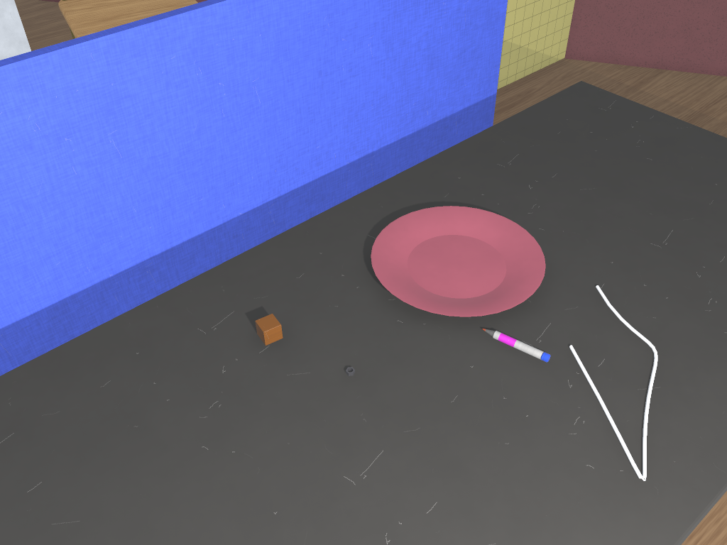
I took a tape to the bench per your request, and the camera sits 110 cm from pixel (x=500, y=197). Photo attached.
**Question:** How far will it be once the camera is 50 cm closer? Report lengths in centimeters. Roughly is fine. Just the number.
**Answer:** 60

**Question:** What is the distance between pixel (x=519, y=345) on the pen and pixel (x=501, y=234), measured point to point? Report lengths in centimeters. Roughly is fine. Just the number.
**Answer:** 21

